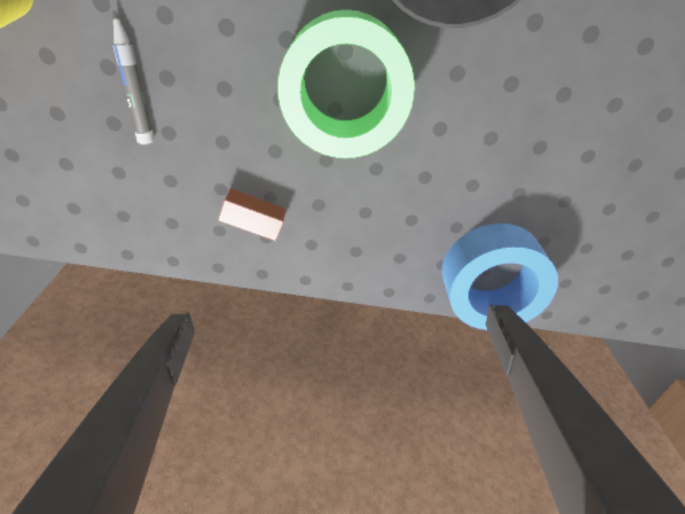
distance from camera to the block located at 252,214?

Around 45.7 cm.

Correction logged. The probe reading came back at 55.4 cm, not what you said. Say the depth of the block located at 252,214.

The camera is 55.4 cm from the block located at 252,214.

